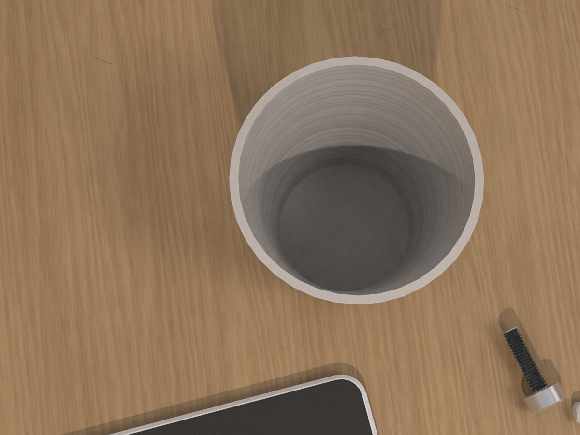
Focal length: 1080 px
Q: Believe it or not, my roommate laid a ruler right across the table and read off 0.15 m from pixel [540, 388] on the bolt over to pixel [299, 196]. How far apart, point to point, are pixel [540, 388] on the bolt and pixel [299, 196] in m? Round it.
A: 0.15
